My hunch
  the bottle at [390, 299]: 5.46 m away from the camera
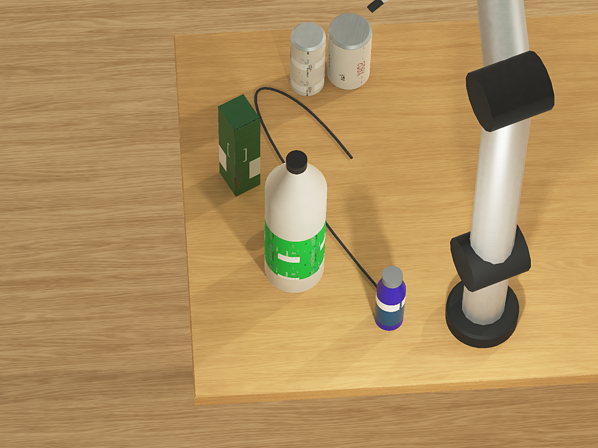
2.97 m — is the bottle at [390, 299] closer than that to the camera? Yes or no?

no

